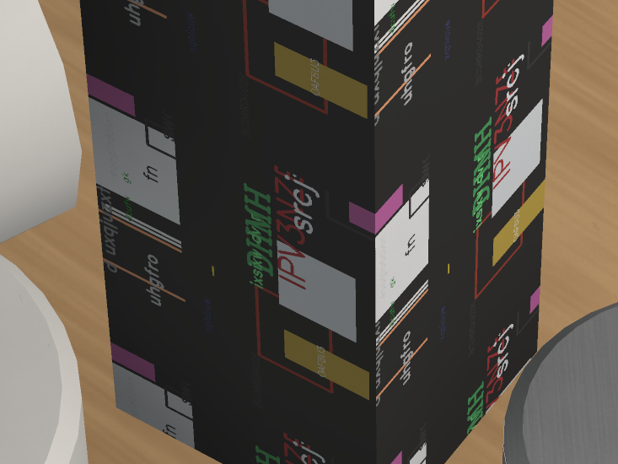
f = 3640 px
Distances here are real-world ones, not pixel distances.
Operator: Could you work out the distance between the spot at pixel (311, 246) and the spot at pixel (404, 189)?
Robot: approx. 26 millimetres
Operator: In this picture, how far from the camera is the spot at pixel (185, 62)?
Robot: approx. 731 millimetres
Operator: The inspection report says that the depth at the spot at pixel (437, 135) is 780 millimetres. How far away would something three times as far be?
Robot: 2340 millimetres
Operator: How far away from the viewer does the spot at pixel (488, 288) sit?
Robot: approx. 846 millimetres
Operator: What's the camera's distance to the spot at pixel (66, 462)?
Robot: approx. 832 millimetres
